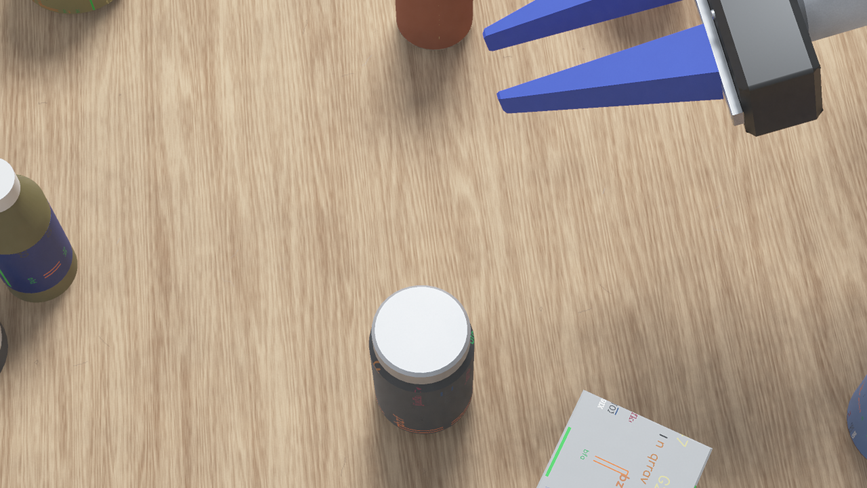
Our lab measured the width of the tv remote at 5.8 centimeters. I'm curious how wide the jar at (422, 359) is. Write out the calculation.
Depth ≈ 85.6 cm
Edges: (370, 359), (473, 359)
Span in the image = 473 - 370 = 103 px
Focal length ≈ 1510 px
Real span = depth × span in the image / focal length = 85.6 × 103 / 1510 = 5.8 cm
